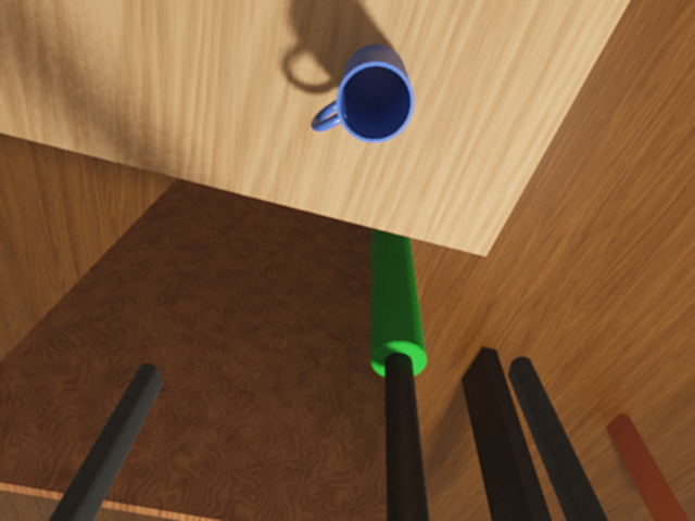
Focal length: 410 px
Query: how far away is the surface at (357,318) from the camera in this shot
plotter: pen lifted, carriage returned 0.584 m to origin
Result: 0.911 m.
